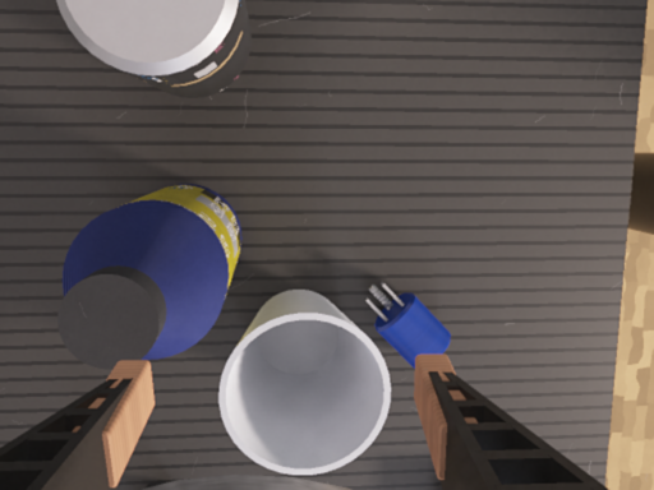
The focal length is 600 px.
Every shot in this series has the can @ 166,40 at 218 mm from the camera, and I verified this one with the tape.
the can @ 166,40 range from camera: 218 mm
